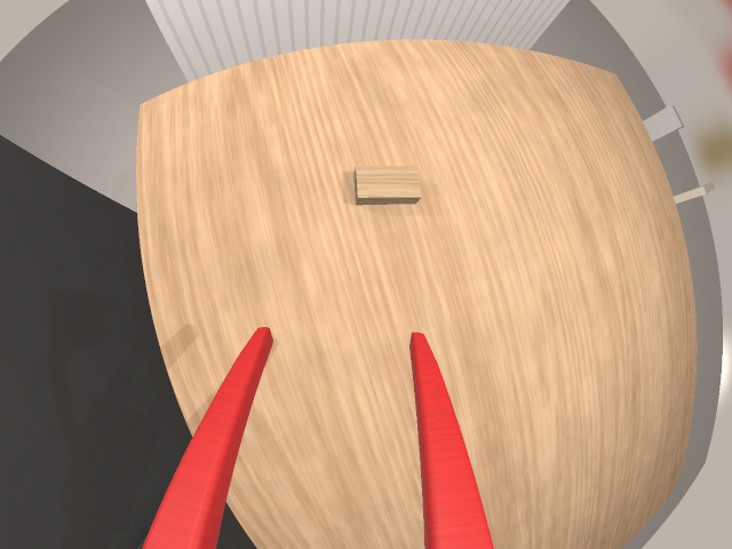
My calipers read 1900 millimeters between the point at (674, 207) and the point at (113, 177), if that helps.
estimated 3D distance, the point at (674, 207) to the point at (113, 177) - 1900 millimeters
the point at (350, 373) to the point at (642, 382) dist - 483 millimeters
